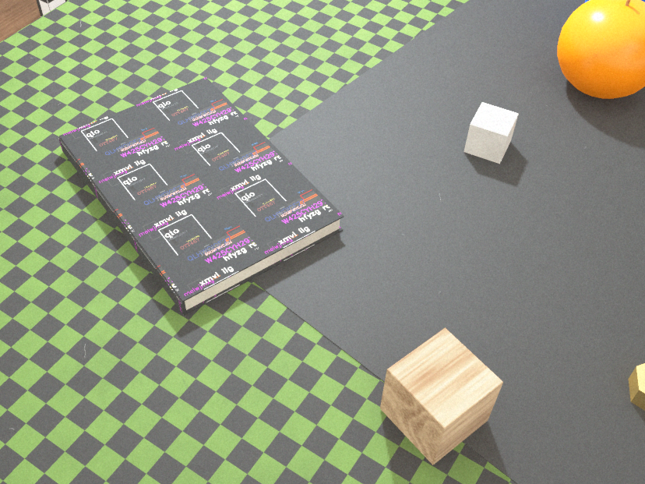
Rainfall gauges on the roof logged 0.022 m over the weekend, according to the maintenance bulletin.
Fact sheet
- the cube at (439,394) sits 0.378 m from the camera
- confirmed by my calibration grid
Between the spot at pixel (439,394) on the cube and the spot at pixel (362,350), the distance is 0.074 m.
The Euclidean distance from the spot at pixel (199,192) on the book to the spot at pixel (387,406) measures 0.188 m.
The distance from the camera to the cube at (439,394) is 0.378 m.
